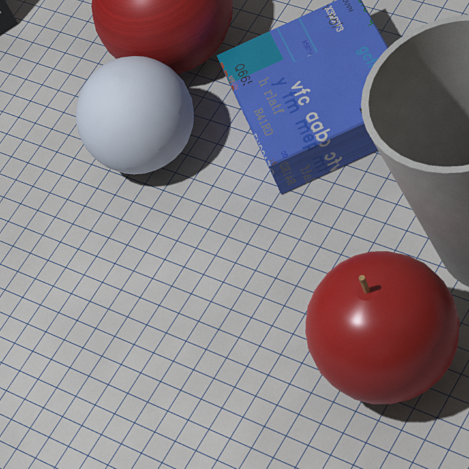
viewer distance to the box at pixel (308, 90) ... 822 mm
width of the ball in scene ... 55 mm
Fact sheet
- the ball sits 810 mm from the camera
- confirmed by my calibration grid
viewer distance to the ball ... 810 mm
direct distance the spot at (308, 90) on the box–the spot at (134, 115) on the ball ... 83 mm
